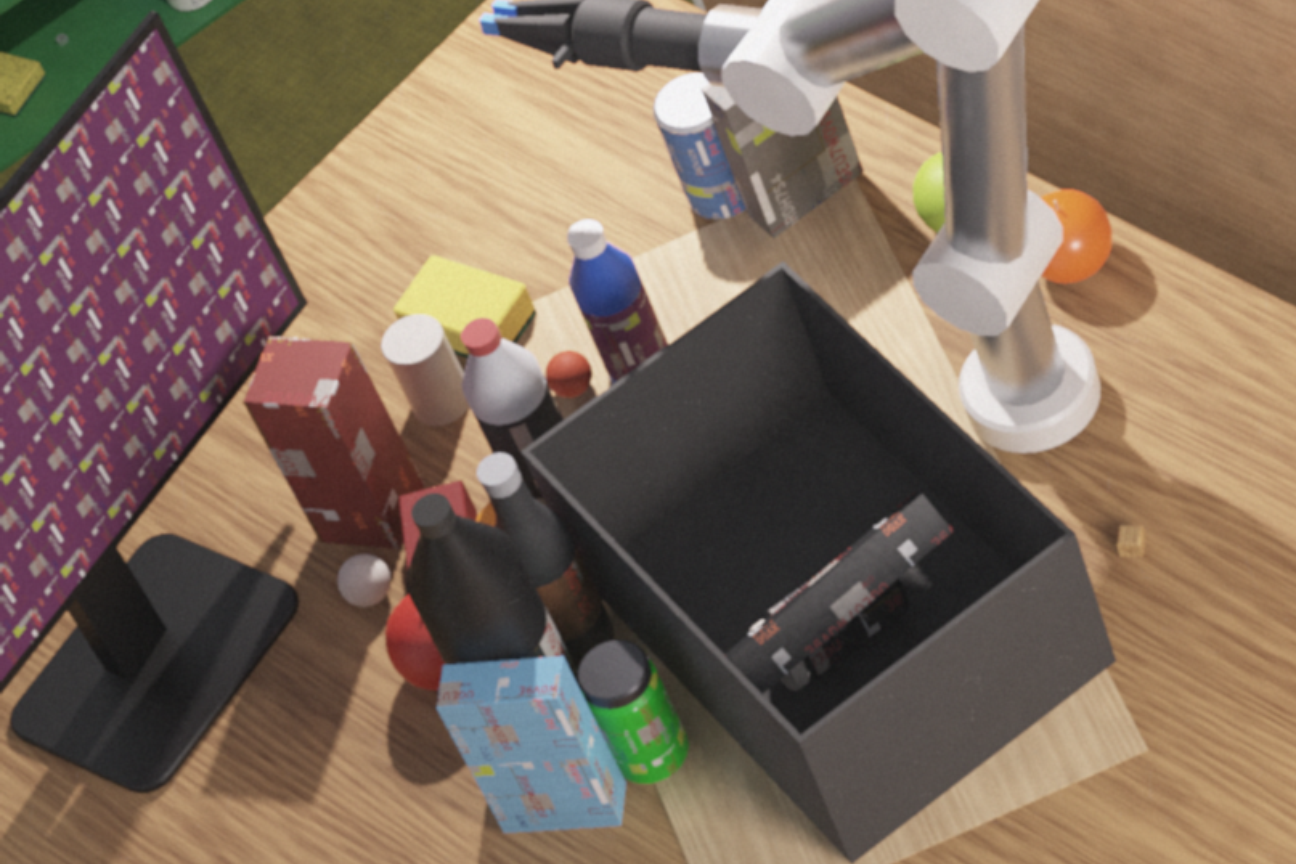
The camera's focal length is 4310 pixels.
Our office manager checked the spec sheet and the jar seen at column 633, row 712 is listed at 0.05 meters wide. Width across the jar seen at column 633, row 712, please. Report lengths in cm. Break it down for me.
True size ~ 5.0 cm, as given
No estimate is needed, so the answer is 5.0 cm.
